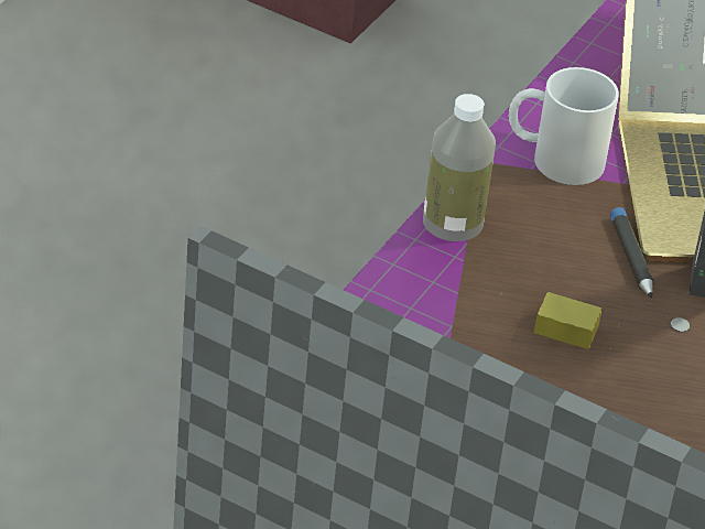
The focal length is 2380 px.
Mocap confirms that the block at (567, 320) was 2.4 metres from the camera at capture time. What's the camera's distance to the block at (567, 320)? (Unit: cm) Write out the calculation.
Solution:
Depth ≈ 240.0 cm (given)
There's nothing to calculate: the depth is 240.0 cm.
